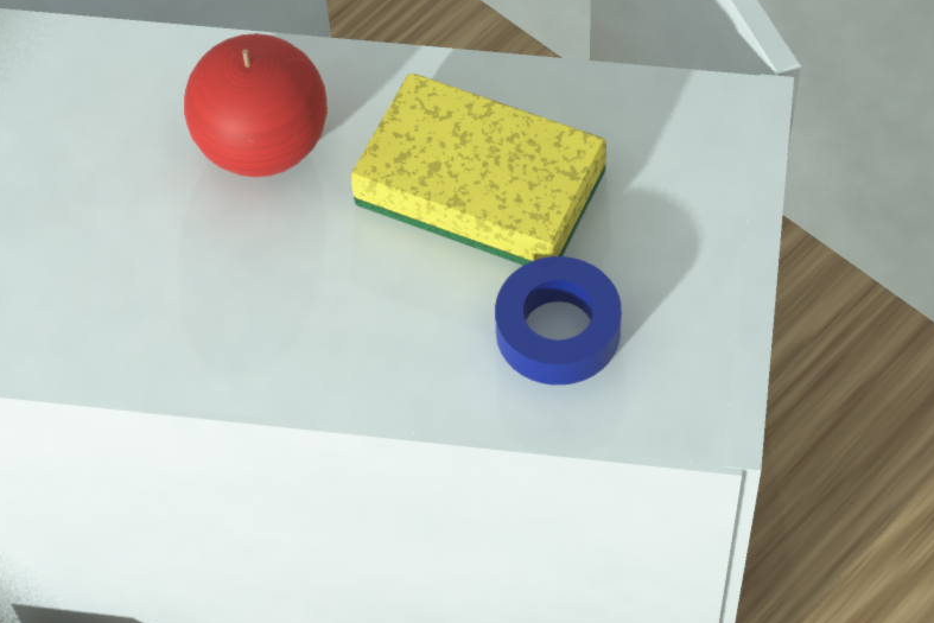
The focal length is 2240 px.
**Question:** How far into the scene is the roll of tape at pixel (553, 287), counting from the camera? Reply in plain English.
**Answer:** The distance from the camera to the roll of tape at pixel (553, 287) is 103.7 cm.

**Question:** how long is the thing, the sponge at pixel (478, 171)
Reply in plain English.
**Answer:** The true length of the sponge at pixel (478, 171), not its pixel size, is 10.8 cm.

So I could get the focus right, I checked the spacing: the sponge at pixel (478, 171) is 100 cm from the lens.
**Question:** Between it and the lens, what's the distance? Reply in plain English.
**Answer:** The distance from the camera to the sponge at pixel (478, 171) is 100 cm.

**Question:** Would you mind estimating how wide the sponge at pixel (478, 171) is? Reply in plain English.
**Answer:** The true width of the sponge at pixel (478, 171) is 6.8 cm.

